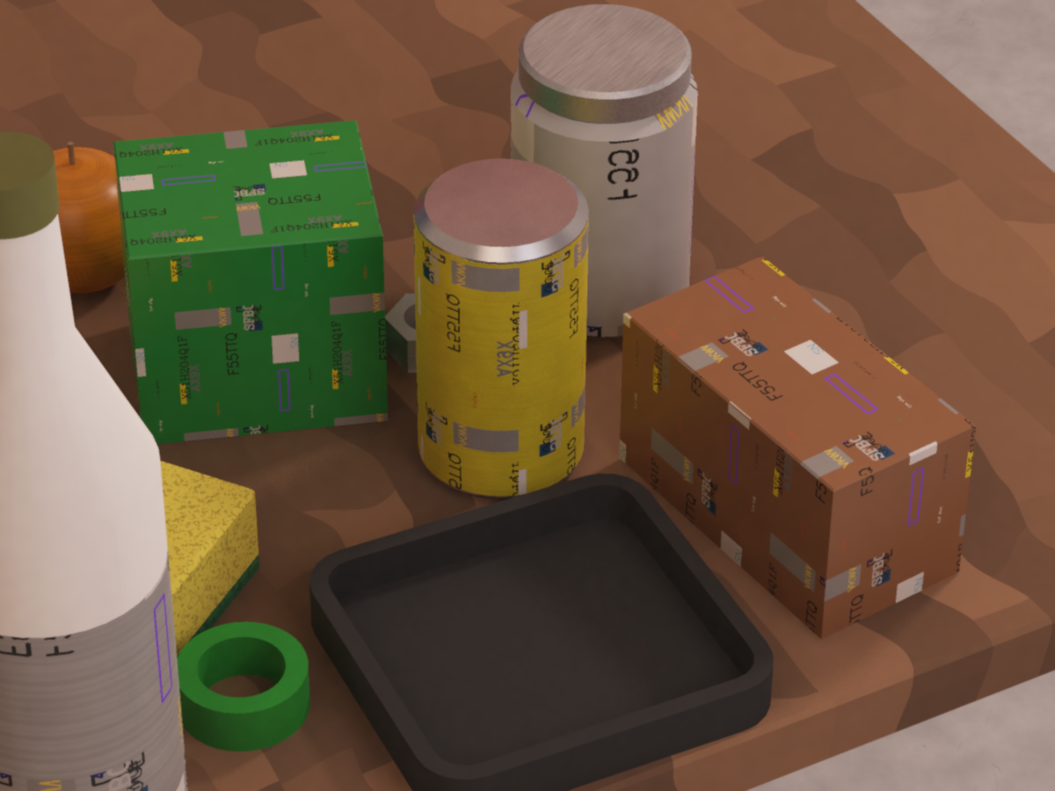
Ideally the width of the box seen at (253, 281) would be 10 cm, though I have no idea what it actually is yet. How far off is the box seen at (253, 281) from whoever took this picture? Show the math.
True size ≈ 10.0 cm
Edges: (127, 293), (383, 271)
Size in the image = √((383 − 127)² + (293 − 271)²) = 257 px
Focal length ≈ 3320 px
Distance = focal length × true size / size in the image = 3320 × 10.0 / 257 = 129.2 cm
